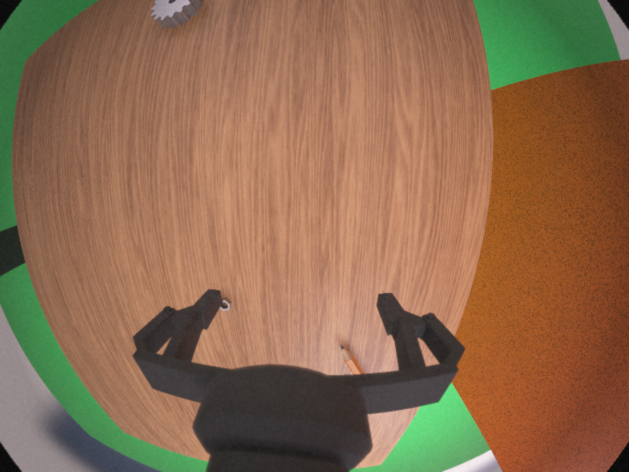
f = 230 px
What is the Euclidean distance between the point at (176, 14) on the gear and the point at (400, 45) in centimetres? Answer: 17.6 centimeters.
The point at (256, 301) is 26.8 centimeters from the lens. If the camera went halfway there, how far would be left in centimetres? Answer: 13.4 centimeters.
